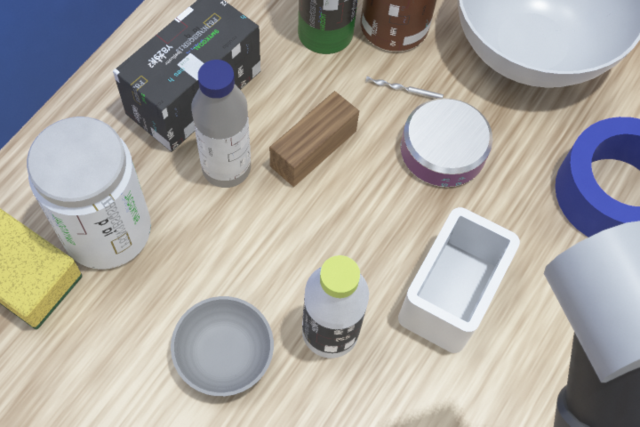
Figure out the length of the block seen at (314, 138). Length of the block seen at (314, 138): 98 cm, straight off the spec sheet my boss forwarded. 98 cm can't be right. It looks like about 98 mm.
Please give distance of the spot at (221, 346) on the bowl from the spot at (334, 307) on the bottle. 144 mm
